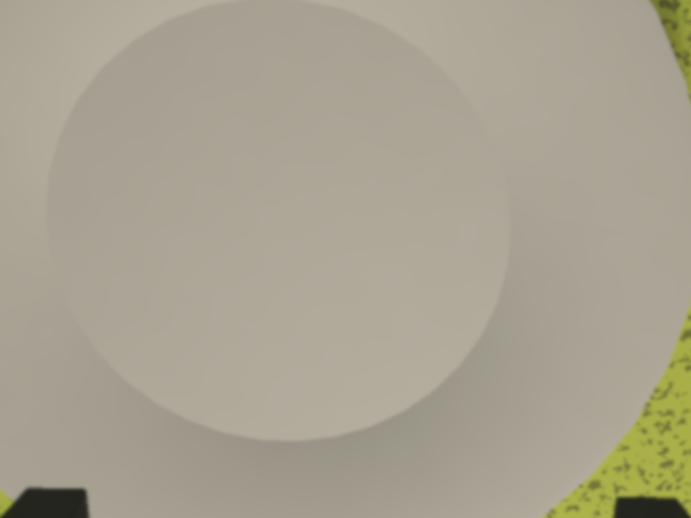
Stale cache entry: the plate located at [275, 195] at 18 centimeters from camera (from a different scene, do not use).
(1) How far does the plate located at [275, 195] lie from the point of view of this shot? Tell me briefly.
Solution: Close to 23.2 centimeters.
